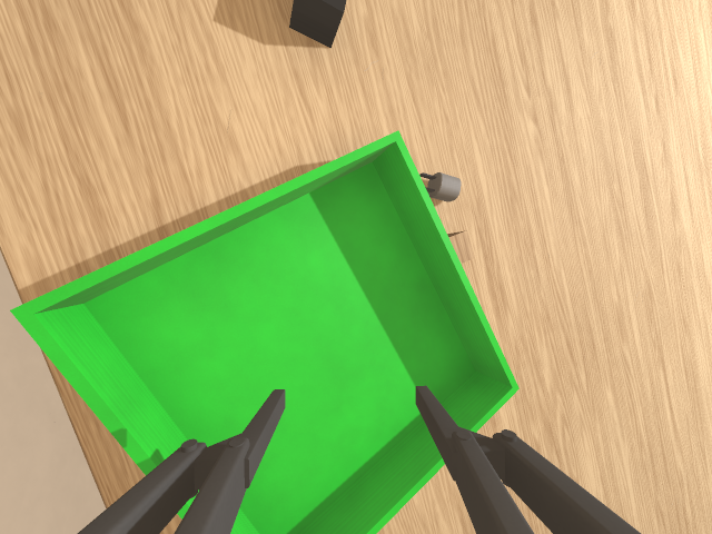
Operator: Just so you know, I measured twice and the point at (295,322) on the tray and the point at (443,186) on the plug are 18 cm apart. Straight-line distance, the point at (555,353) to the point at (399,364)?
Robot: Approx. 22.1 cm.
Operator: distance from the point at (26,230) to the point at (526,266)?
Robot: Approx. 43.5 cm.
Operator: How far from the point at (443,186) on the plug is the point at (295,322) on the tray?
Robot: 18 cm.
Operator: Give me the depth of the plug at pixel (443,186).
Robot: Approx. 25.8 cm.
